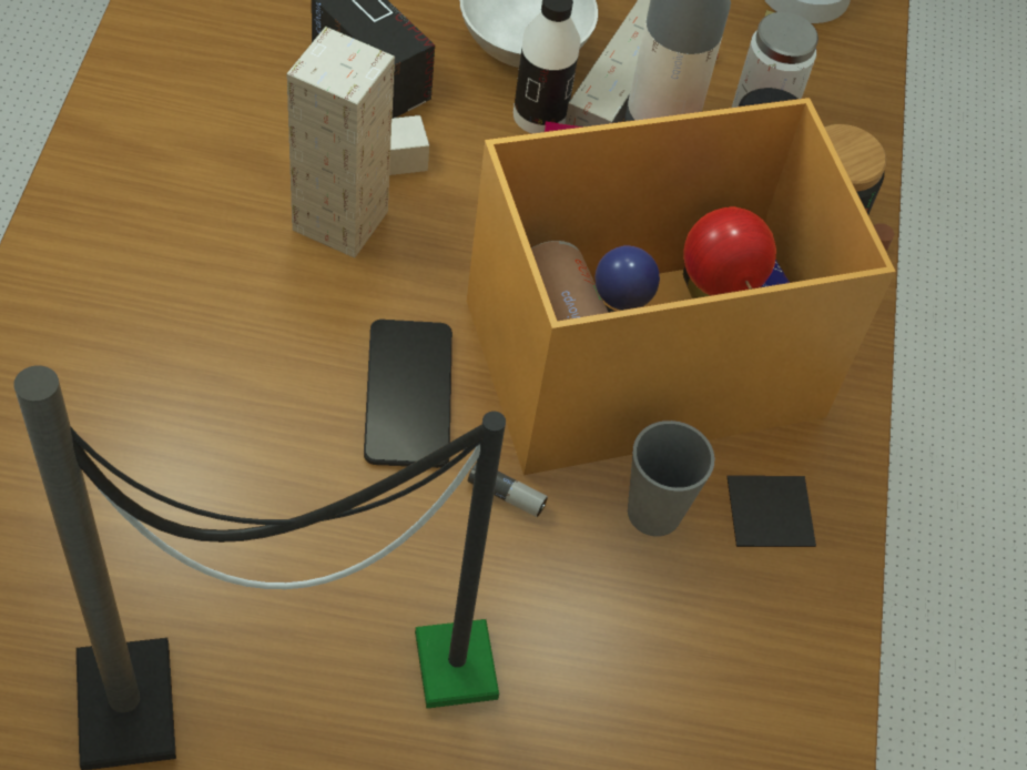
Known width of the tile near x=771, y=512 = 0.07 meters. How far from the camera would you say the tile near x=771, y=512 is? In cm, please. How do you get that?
True span = 7.0 cm (as stated)
Opposite edges: (732, 510), (810, 510)
Span in pixels = 810 - 732 = 78 px
Focal length ≈ 1570 px
Distance from the camera = focal length * true span / span in pixels = 1570 * 7.0 / 78 = 140.9 cm
